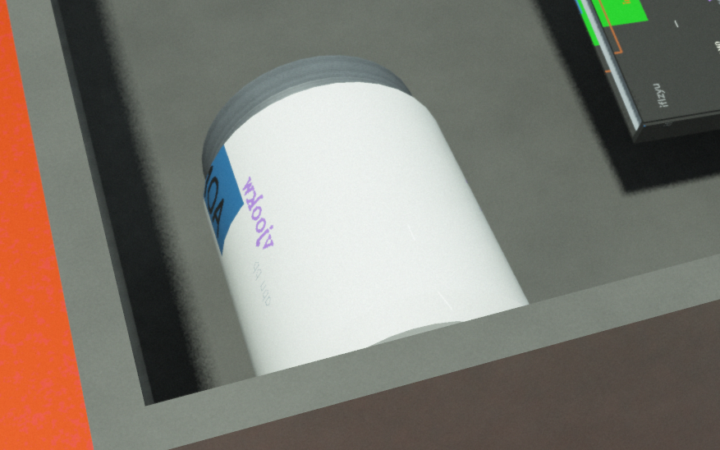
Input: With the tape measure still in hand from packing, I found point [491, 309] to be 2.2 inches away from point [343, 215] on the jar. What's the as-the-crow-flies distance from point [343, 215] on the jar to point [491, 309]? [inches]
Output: 2.2 inches.
